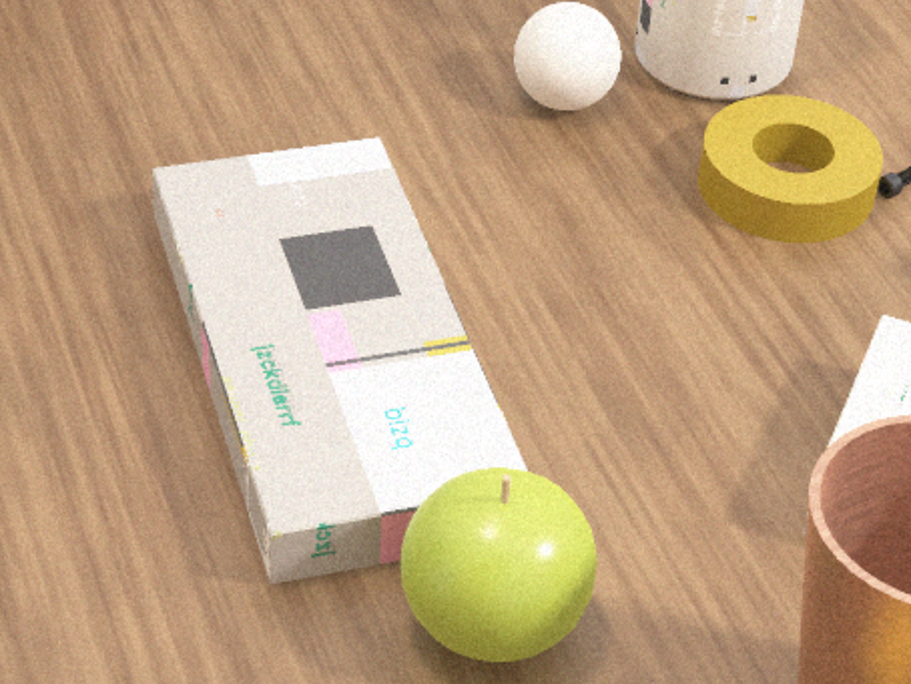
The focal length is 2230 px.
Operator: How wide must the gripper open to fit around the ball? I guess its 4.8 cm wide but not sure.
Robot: The ball has a width of 4.1 cm.
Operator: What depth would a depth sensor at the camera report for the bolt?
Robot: Measured from the camera, the bolt is 87.4 cm away.
